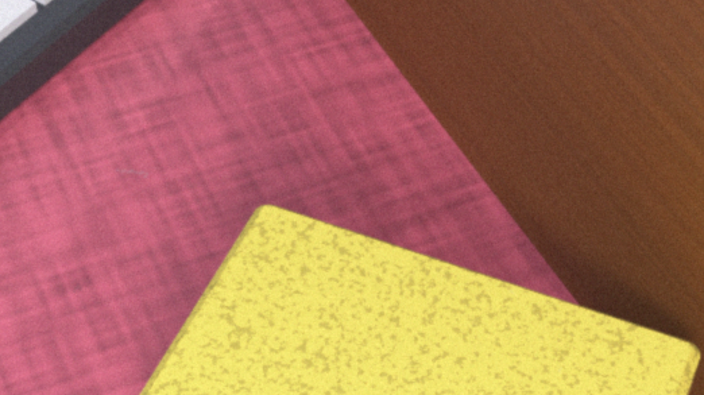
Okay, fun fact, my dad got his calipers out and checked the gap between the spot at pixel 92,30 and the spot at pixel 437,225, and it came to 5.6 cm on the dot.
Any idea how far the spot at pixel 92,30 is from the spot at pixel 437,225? 5.6 cm
